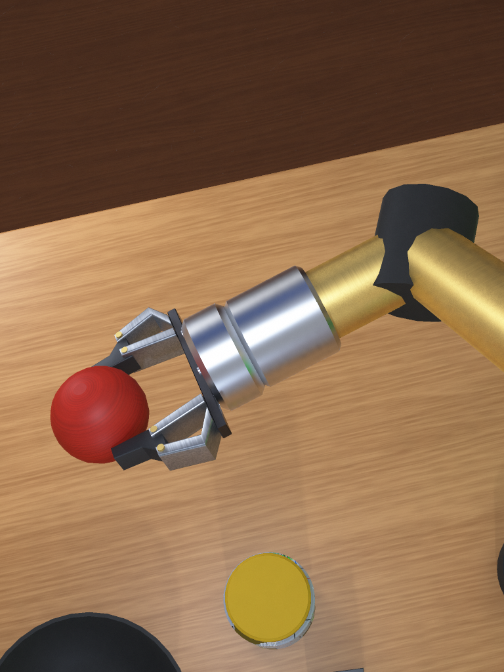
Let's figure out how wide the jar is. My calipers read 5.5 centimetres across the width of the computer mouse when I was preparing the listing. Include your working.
Distance ≈ 74.1 cm
Endpoints: (223, 600), (314, 600)
Size in pixels = 314 - 223 = 91 px
Focal length ≈ 1040 px
Real size = distance × size in pixels / focal length = 74.1 × 91 / 1040 = 6.5 cm
